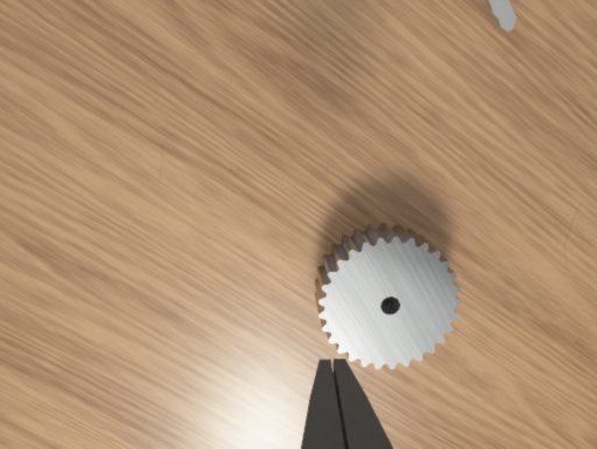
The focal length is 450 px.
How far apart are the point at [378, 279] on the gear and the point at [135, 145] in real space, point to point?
10.4 centimeters.

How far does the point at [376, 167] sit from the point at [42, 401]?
17.3 centimeters.

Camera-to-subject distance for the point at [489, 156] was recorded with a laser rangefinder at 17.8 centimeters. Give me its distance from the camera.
17.8 centimeters.

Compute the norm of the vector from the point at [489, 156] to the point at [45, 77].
16.9 centimeters.

